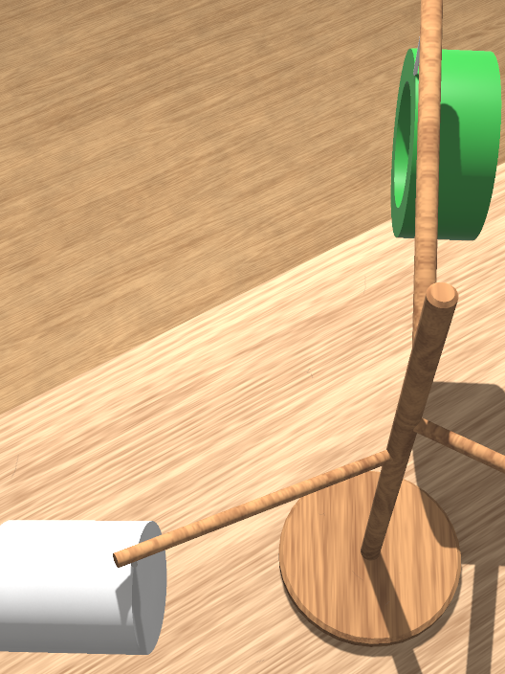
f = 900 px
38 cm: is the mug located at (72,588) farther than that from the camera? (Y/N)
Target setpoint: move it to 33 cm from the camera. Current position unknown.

Y

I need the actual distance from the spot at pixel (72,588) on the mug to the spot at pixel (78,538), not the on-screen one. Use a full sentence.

As the crow flies, the spot at pixel (72,588) on the mug to the spot at pixel (78,538) is 2.8 cm.

